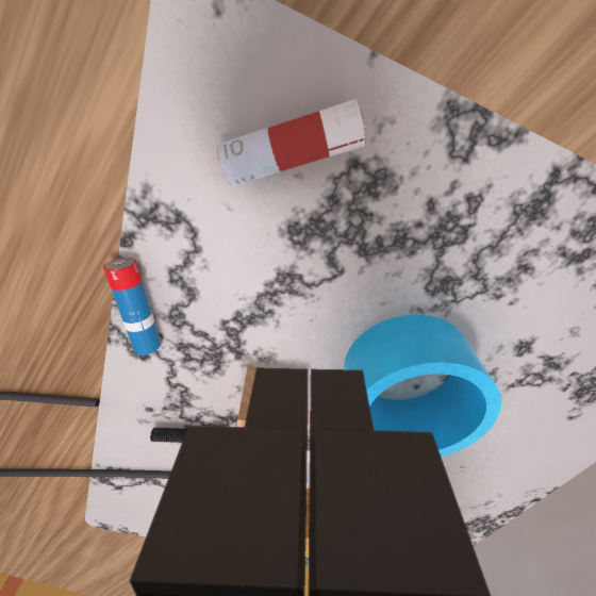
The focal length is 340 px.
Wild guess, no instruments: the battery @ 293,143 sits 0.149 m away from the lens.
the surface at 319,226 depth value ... 0.201 m
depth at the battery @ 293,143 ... 0.158 m
